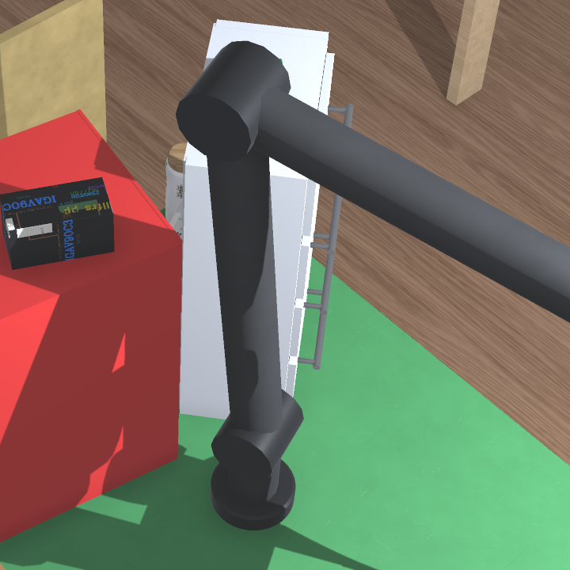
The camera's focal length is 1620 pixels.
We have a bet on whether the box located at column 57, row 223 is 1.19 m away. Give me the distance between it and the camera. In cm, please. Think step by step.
Real size ~ 13.6 cm
Opposite edges: (3, 232), (113, 213)
Size in the image = sqrt((113 - 3)**2 + (232 - 213)**2) = 112 px
Depth = focal length * real size / size in the image = 1620 * 13.6 / 112 = 196.7 cm
